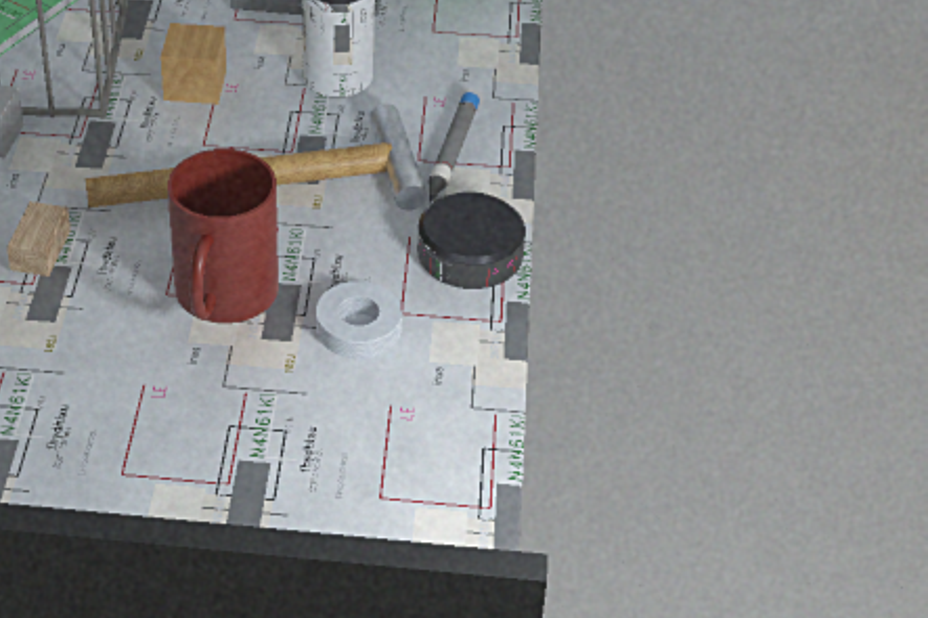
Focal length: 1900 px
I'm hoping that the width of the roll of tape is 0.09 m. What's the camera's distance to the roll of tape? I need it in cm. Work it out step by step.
Real span ≈ 6.4 cm
Endpoints: (317, 319), (401, 319)
Span in the image = 401 − 317 = 84 px
Distance = focal length × real span ÷ span in the image = 1900 × 6.4 ÷ 84 = 144.8 cm
